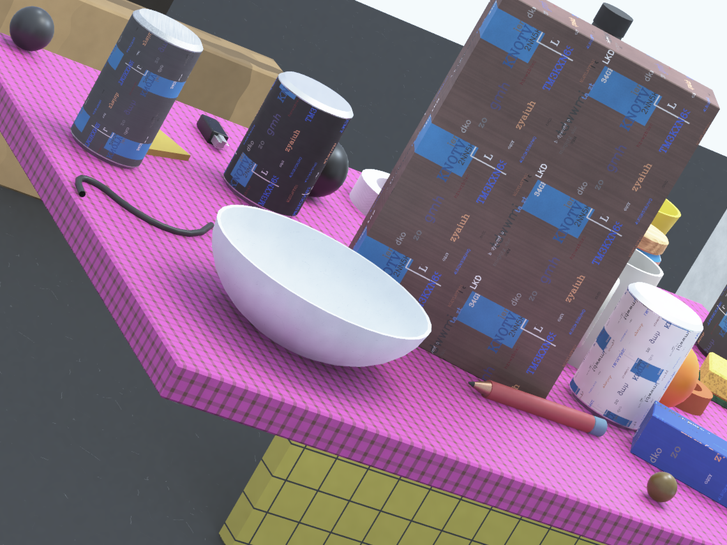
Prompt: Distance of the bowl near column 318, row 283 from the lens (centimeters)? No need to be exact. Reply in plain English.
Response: The distance between the lens and the bowl near column 318, row 283 is 264 cm.

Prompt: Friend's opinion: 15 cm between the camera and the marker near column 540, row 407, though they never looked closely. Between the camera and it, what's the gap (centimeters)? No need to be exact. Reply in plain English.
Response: The marker near column 540, row 407 is at a depth of 270 cm.

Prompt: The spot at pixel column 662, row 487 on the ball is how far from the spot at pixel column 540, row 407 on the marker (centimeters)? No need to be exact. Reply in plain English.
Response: The distance from the spot at pixel column 540, row 407 on the marker to the spot at pixel column 662, row 487 on the ball is 12 cm.

